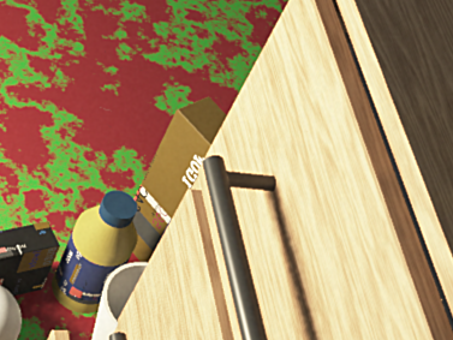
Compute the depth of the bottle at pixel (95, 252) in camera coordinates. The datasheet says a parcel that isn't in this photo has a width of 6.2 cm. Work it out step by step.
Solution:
True size ≈ 5.1 cm
Opposite edges: (70, 237), (124, 264)
Size in the image = √((124 − 70)² + (264 − 237)²) = 60 px
Focal length ≈ 1030 px
Distance = focal length × true size / size in the image = 1030 × 5.1 / 60 = 87.5 cm
